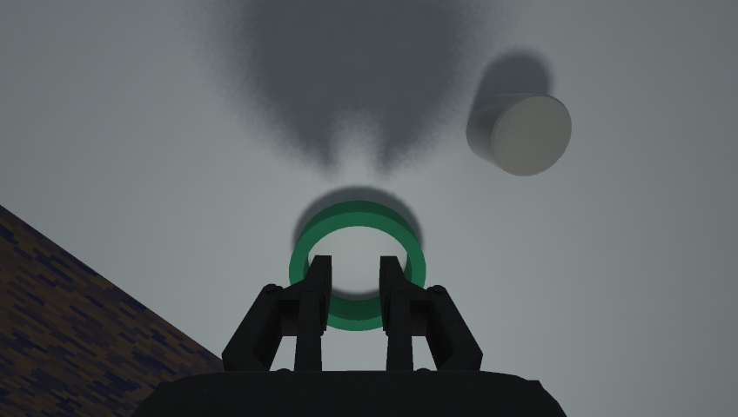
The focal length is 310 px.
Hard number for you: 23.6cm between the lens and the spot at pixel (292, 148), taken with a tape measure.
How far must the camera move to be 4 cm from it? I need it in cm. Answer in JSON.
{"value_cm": 19.6}
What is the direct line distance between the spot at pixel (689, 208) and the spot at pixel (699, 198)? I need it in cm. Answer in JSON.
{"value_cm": 1.1}
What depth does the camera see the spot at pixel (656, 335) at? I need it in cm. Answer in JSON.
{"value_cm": 31.4}
